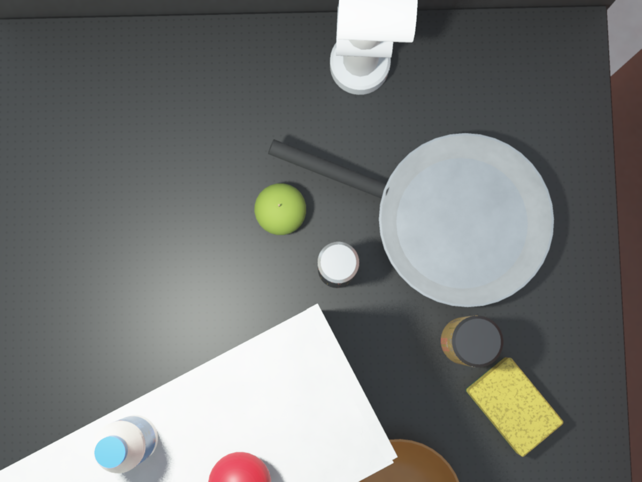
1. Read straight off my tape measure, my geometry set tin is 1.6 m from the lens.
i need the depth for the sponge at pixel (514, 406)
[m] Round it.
1.29 m
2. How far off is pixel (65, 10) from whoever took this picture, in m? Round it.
1.37 m
